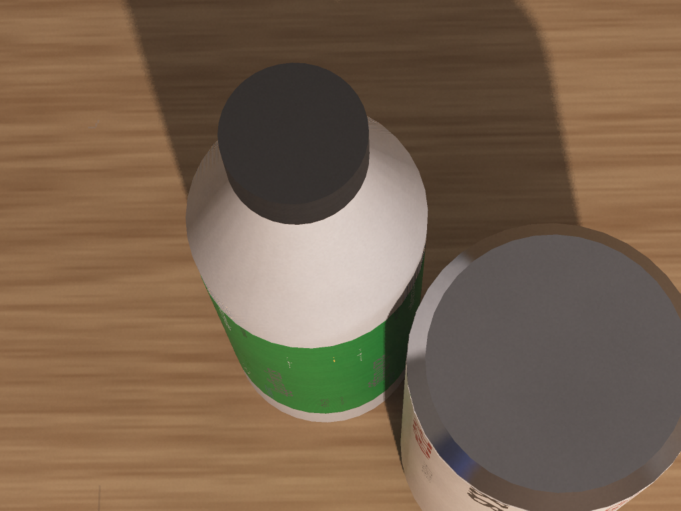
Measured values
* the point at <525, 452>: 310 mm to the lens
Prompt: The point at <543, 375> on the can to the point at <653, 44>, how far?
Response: 190 mm

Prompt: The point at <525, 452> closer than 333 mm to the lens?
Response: Yes

